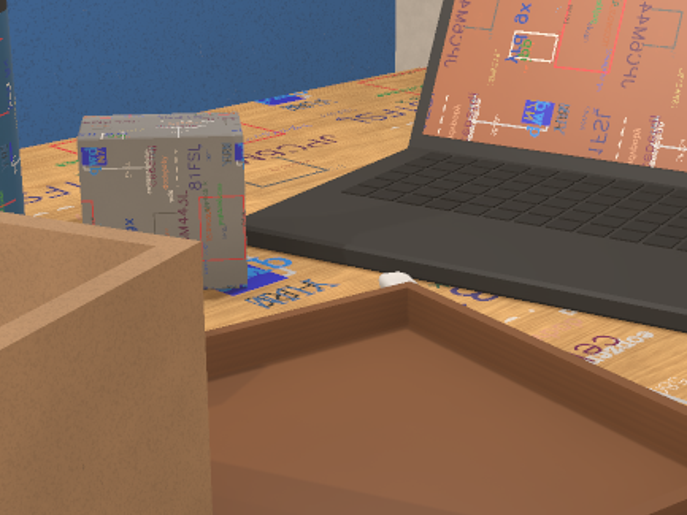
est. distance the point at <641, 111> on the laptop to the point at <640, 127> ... 0.4 inches.
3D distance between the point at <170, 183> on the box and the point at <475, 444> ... 9.2 inches.
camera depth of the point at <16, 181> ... 24.9 inches.
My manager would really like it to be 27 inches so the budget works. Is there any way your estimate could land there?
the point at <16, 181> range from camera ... 24.9 inches.
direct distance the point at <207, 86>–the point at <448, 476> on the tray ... 33.5 inches.
